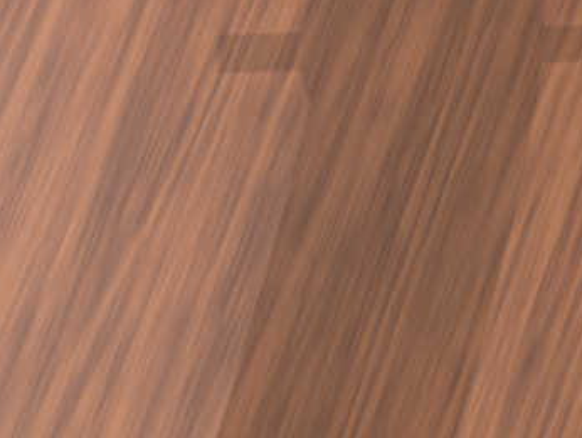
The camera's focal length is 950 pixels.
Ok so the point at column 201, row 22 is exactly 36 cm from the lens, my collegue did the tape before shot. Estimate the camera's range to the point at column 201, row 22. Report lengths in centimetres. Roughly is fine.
It's 36 cm away.
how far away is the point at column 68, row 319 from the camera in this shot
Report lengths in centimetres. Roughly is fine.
35 cm from the camera.
